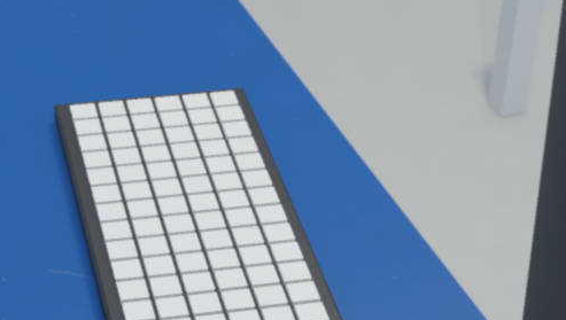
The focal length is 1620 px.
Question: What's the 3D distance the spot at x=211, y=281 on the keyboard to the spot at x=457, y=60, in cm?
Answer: About 189.6 centimetres.

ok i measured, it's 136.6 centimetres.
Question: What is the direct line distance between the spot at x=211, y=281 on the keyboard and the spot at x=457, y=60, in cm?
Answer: 136.6 centimetres.

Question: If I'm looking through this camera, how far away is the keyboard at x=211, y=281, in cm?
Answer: About 66.8 centimetres.

